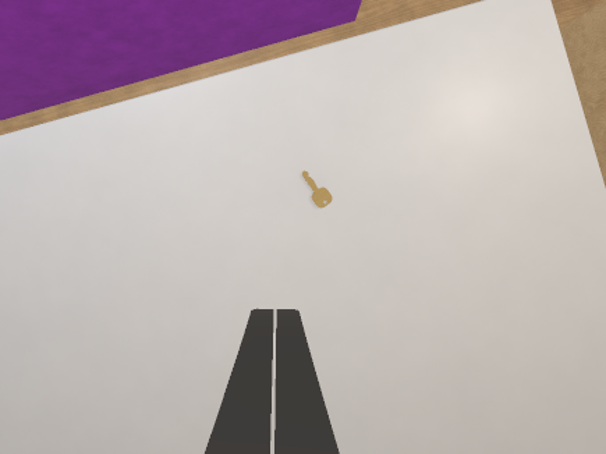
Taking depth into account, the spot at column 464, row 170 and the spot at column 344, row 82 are 0.164 m apart.
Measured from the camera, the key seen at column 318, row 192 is 0.369 m away.
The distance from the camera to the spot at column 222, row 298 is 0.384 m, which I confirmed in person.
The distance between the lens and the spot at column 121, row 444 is 0.401 m.
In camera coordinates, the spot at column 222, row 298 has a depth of 0.384 m.
